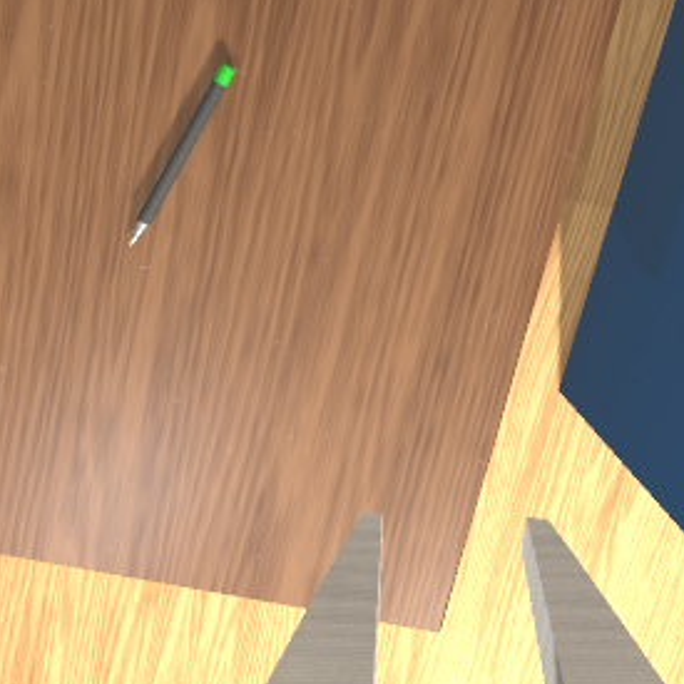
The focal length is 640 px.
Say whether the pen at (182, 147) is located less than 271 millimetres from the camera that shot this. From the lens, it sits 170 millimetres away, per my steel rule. yes
